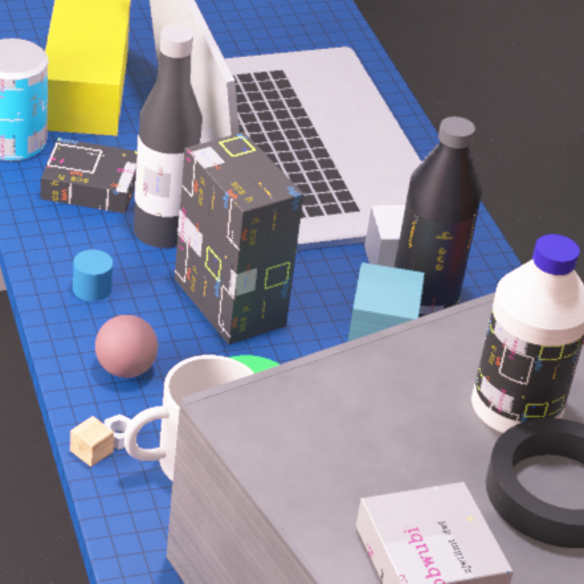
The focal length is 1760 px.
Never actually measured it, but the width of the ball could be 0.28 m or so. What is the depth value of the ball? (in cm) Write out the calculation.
Actual size ≈ 5.4 cm
Endpoints: (96, 346), (156, 346)
Size in the image = 156 - 96 = 60 px
Depth = focal length * actual size / size in the image = 1760 * 5.4 / 60 = 158.4 cm
